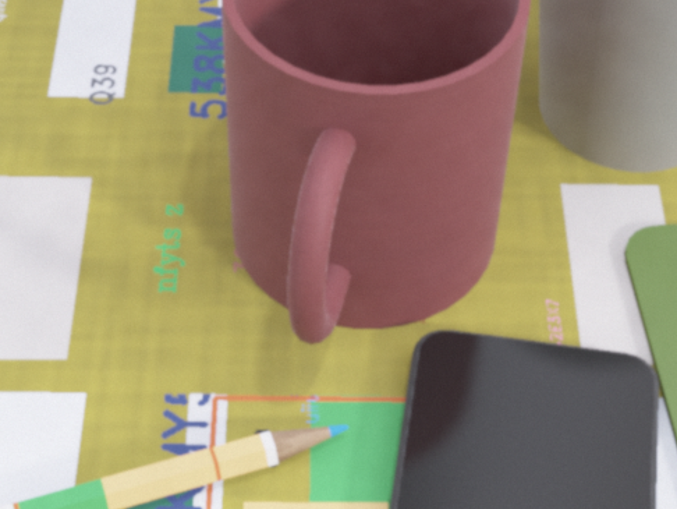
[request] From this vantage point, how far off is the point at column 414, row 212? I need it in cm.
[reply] Looks like 43.3 cm.
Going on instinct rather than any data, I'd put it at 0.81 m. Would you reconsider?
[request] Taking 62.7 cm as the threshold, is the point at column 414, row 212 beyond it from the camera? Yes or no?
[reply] No
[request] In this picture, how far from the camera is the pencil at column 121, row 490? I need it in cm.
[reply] Its depth is about 42.3 cm.
